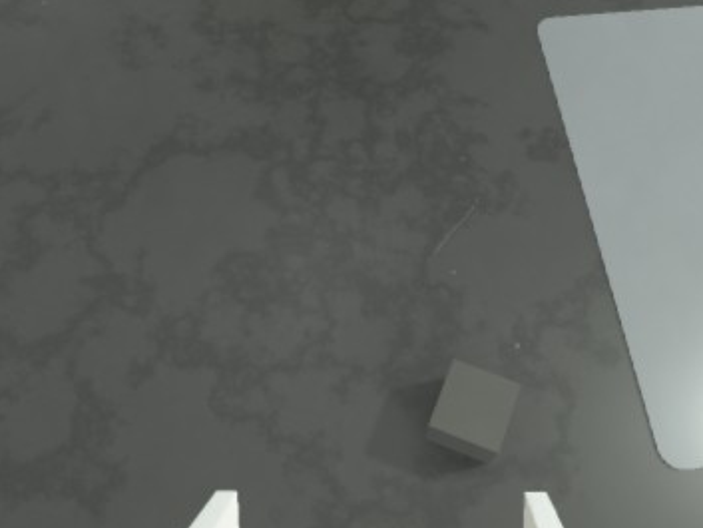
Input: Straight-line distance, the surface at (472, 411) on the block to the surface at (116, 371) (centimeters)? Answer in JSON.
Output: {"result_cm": 15.6}
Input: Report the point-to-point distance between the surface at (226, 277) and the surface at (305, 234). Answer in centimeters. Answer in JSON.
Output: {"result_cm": 4.2}
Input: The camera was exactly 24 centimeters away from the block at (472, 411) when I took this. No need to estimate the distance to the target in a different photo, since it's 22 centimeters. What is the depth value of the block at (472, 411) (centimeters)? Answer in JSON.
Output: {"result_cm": 24}
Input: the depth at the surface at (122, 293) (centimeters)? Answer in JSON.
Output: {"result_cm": 30.4}
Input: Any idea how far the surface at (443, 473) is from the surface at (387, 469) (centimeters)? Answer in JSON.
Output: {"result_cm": 2.3}
